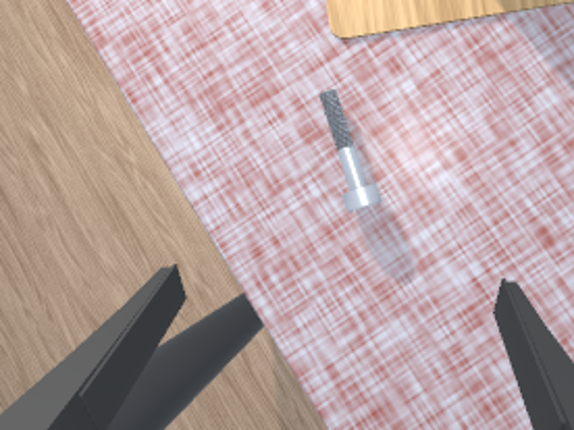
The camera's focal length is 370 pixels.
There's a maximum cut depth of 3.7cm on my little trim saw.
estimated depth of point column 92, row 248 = 127.1cm
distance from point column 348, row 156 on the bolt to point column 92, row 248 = 121.1cm
